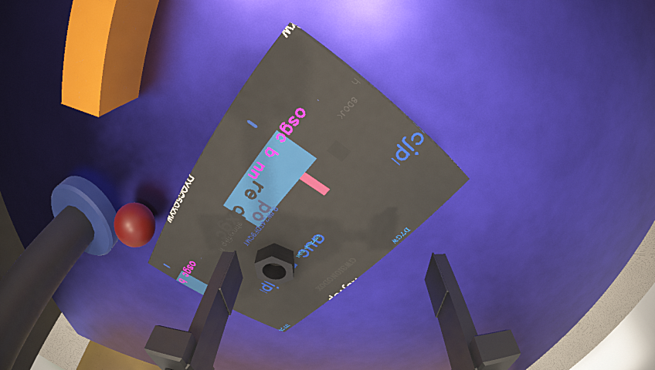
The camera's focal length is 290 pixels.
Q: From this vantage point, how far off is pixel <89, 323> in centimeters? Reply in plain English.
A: Estimated at 35.3 cm.
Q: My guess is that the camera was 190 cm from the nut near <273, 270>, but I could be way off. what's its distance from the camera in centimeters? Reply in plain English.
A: Looks like 19.8 cm.
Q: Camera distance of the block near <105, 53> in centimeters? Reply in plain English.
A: It's about 11.8 cm away.
